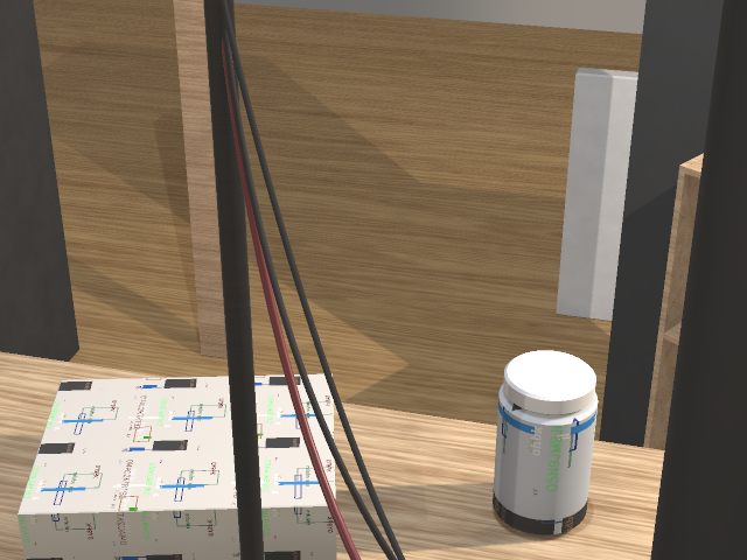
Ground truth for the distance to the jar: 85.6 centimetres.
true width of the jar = 6.7 centimetres
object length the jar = 13.3 centimetres
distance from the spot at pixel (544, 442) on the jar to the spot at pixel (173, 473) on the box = 26.2 centimetres
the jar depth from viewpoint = 85.6 centimetres
